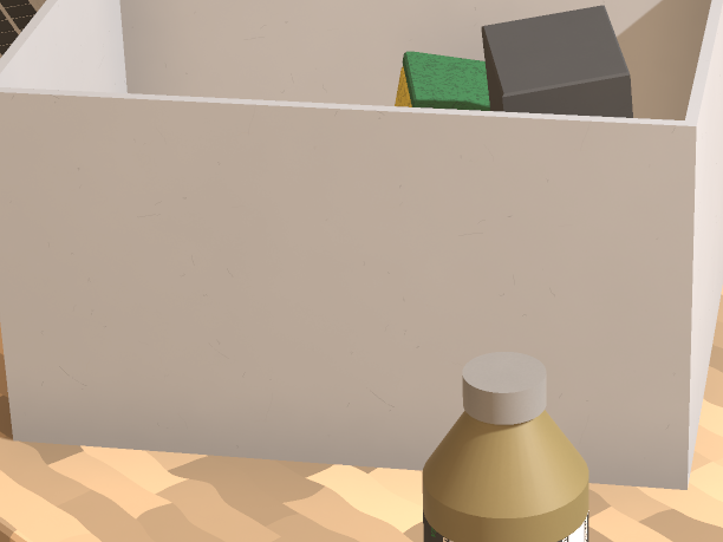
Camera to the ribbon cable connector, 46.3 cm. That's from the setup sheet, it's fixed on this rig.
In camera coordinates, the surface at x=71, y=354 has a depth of 118.9 cm.
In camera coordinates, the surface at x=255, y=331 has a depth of 116.5 cm.
